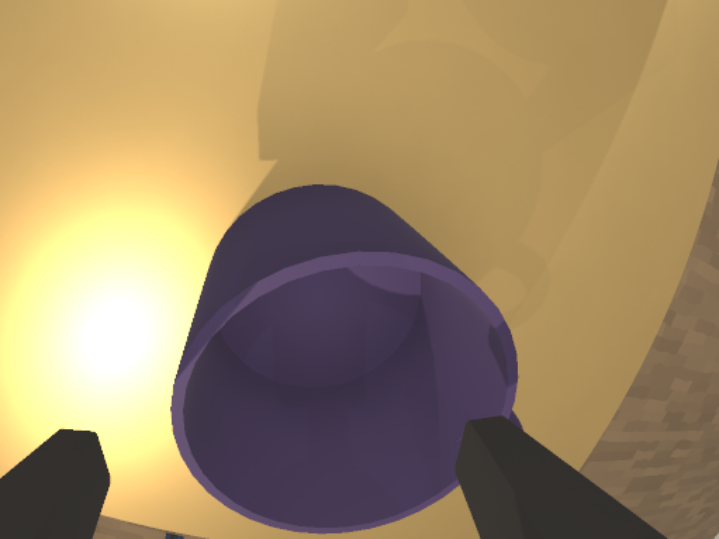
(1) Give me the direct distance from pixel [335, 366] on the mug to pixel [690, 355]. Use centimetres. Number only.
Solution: 209
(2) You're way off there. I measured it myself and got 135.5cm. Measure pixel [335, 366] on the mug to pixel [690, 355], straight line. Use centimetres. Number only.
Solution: 135.5
